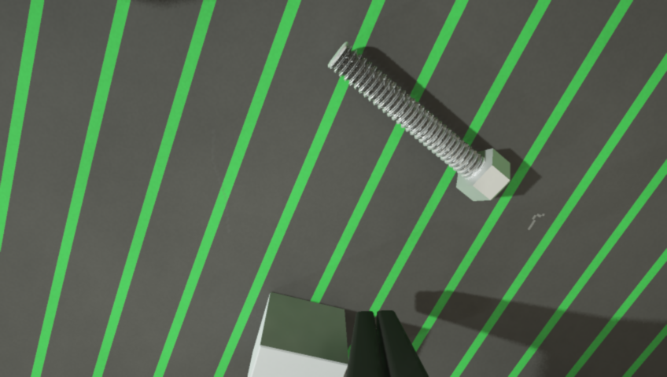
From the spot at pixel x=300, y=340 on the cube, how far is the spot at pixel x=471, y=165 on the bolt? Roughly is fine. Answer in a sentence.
That's roughly 0.07 m.
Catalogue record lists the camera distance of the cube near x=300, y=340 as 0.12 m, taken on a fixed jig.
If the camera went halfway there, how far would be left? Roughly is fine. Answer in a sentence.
That comes to 0.06 m.
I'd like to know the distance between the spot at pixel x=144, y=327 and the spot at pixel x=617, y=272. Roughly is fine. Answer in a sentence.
It comes to 0.16 m.
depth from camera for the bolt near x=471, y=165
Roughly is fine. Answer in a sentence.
That's 0.11 m.
